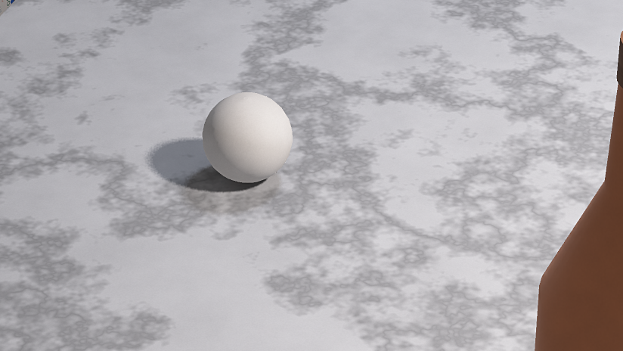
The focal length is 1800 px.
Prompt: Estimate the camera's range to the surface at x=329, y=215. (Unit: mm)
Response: 1108 millimetres

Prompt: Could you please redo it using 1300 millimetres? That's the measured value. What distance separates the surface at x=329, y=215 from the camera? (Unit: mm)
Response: 1300 millimetres

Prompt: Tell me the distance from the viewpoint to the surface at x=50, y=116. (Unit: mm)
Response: 1425 millimetres

